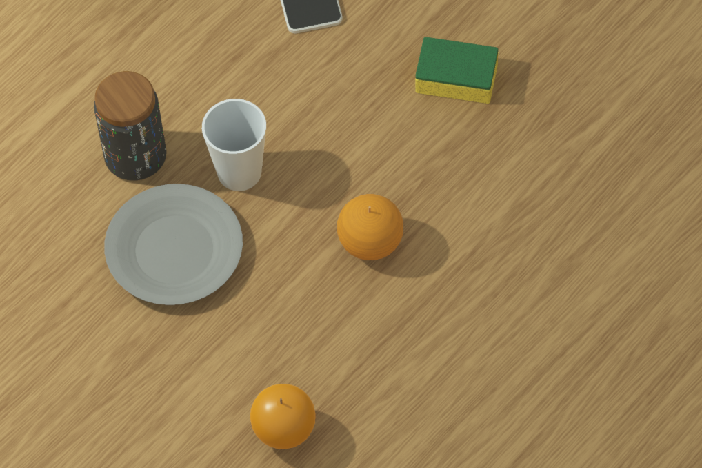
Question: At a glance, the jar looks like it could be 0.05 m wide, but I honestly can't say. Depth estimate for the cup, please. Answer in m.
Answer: 3.19 m

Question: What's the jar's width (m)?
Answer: 0.07 m

